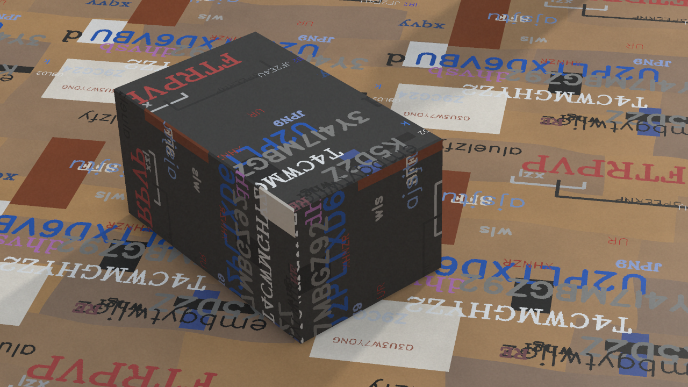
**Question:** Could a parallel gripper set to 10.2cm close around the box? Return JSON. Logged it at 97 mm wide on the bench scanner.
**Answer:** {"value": true}

